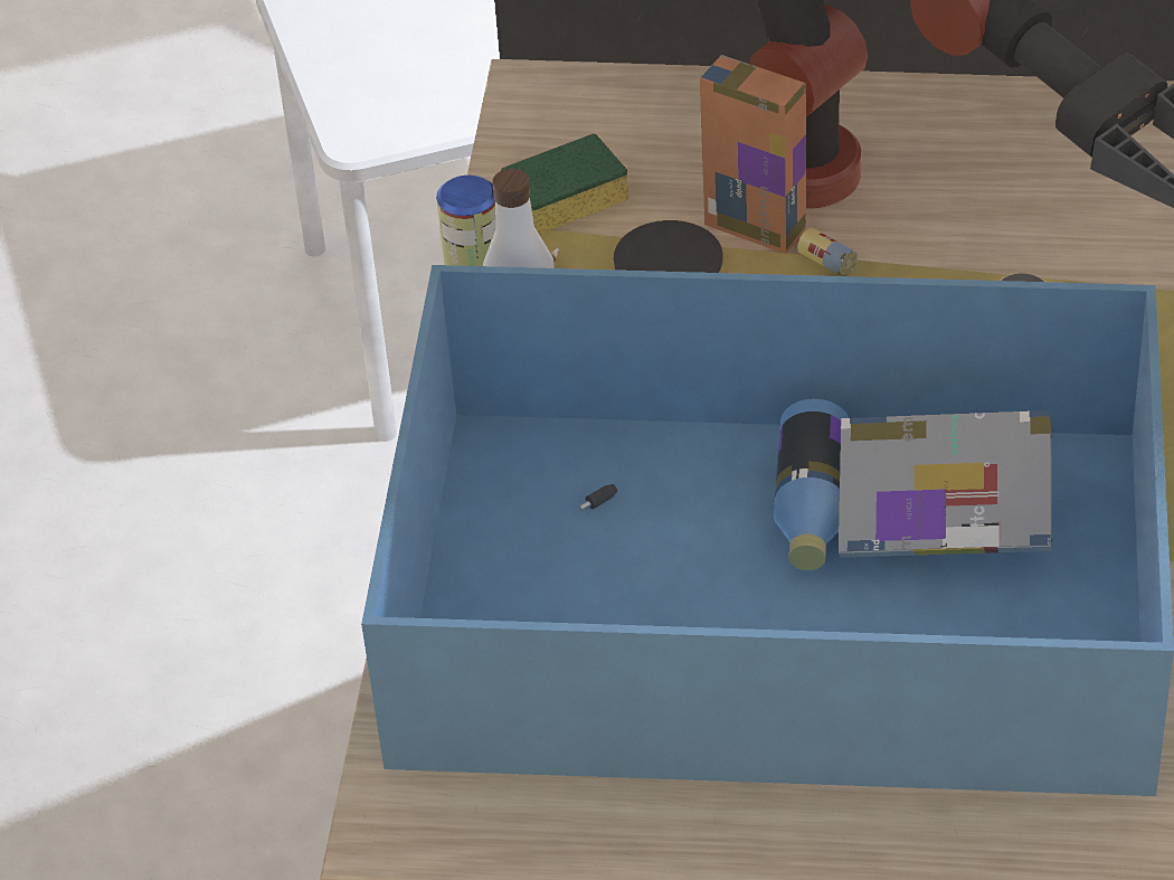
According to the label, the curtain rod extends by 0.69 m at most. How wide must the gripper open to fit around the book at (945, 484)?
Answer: 0.12 m
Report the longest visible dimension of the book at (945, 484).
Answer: 0.17 m
